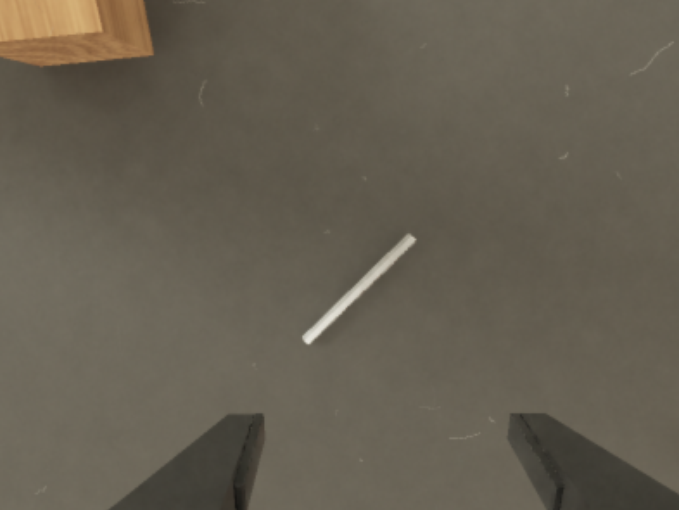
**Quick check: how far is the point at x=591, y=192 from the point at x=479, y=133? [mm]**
approx. 42 mm

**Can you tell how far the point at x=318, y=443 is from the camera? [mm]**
approx. 176 mm

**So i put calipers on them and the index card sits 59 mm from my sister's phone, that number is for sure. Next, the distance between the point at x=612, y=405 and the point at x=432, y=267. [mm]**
approx. 89 mm

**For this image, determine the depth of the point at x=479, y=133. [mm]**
approx. 151 mm

